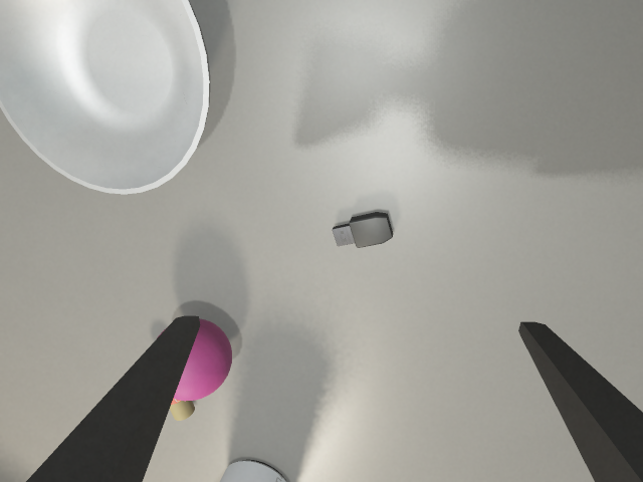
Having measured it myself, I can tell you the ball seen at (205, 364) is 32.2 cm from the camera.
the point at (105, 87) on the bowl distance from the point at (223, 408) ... 30.3 cm
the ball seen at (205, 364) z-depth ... 32.2 cm
